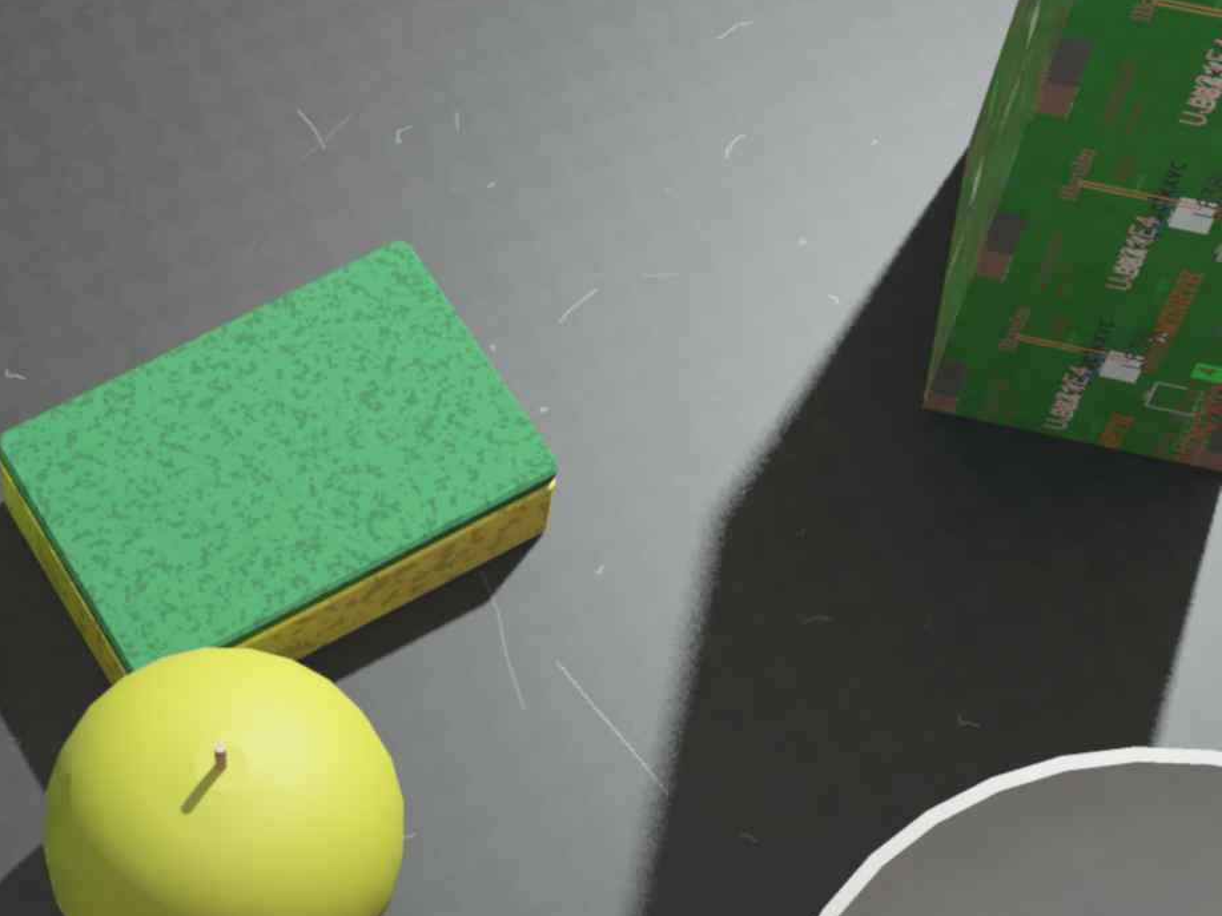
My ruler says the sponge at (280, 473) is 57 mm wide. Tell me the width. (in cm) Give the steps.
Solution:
Physical size = 5.7 cm (your figure)
There's nothing to calculate: the width is 5.7 cm.
